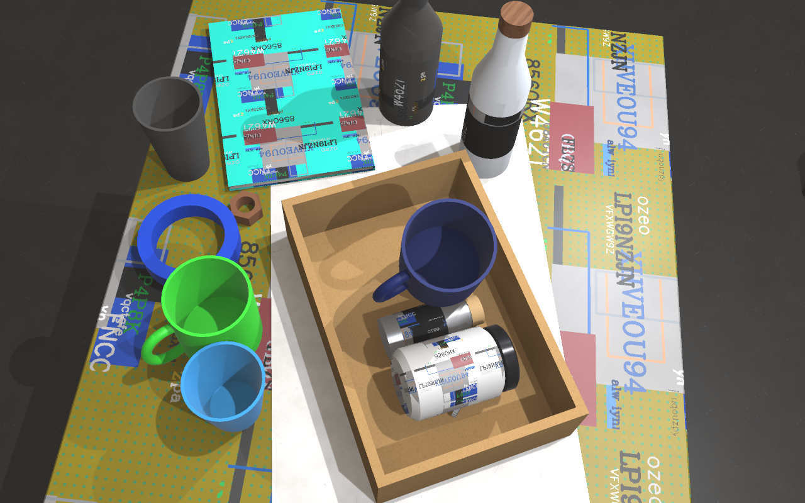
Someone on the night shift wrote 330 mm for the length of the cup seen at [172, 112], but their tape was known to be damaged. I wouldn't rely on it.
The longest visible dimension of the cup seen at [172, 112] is 115 mm.
